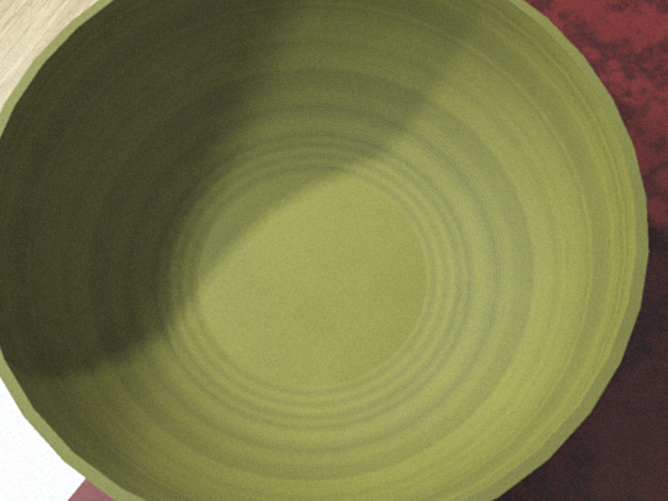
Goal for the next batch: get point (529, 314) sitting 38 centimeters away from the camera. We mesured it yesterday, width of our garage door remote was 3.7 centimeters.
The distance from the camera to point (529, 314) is 28.4 centimeters.
